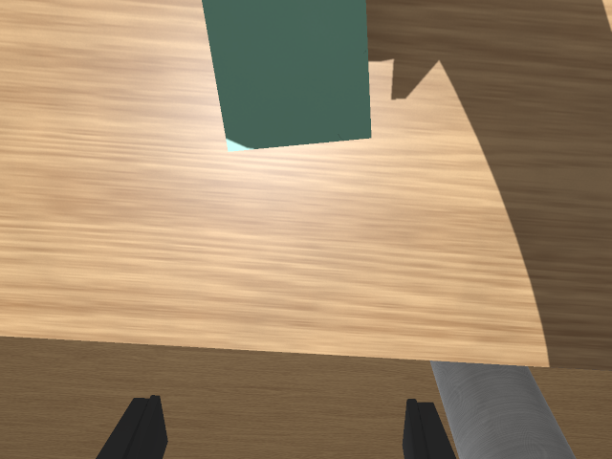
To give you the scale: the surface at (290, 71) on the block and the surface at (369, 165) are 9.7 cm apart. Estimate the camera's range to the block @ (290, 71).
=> 19.3 cm
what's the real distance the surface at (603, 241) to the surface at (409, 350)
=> 12.7 cm
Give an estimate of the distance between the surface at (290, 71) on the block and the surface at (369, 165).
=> 9.7 cm
